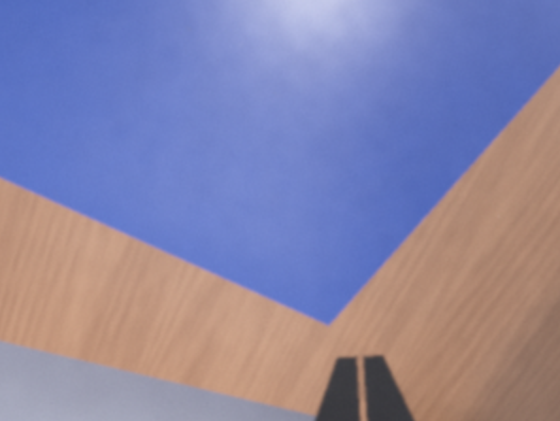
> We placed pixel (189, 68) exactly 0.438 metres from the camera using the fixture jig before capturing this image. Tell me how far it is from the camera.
0.438 metres.
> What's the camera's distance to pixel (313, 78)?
0.44 metres.
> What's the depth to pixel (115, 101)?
0.451 metres.
